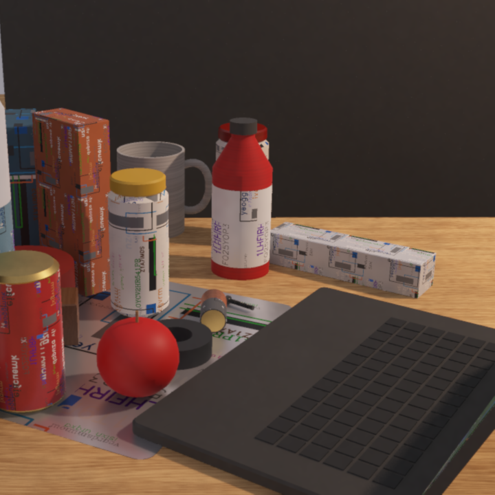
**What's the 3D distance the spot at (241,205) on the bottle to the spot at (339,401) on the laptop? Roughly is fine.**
The distance is about 12 inches.

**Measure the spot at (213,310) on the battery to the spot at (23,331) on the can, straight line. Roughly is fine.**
9 inches or so.

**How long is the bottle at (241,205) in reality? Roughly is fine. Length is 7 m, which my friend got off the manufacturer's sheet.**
That 7 m doesn't fit this picture. I'd estimate 7 inches.

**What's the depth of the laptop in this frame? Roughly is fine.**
Roughly 28 inches.

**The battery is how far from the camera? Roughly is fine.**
It's roughly 34 inches from the lens.

